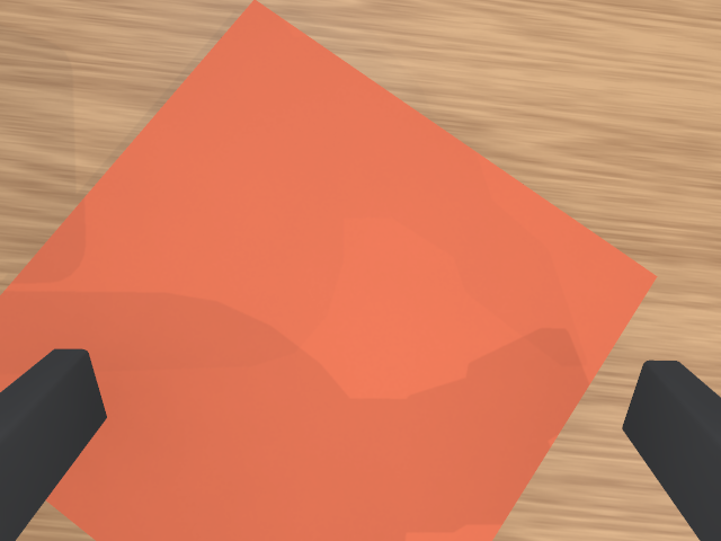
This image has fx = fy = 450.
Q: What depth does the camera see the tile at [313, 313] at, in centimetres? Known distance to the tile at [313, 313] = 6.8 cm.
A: 6.8
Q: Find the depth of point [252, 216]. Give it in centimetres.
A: 7
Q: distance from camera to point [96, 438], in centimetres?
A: 6.5
